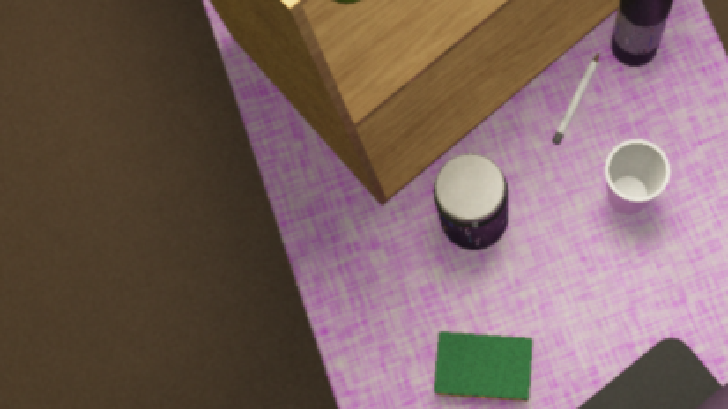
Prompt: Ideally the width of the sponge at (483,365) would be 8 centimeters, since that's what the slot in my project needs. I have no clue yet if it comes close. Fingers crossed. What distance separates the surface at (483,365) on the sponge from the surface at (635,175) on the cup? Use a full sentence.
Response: Measured in 3D, the distance from the surface at (483,365) on the sponge to the surface at (635,175) on the cup is 30 centimeters.

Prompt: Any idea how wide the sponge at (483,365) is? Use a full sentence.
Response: The sponge at (483,365) has a width of 7 centimeters.

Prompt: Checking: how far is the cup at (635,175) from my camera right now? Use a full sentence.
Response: The camera sees the cup at (635,175) at a depth of 126 centimeters.

